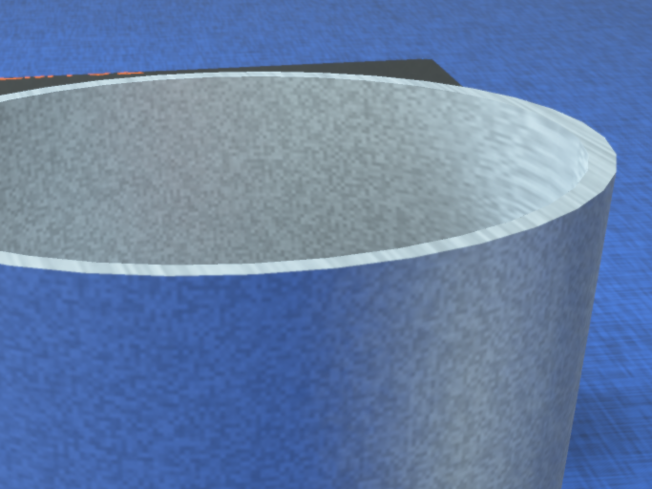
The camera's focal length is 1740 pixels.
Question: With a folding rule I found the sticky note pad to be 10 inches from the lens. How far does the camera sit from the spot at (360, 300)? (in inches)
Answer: 6 inches.

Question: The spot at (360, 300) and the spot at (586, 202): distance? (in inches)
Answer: 1 inch.

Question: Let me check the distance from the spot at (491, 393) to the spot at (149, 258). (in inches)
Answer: 3 inches.

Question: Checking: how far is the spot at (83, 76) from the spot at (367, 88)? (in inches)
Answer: 6 inches.

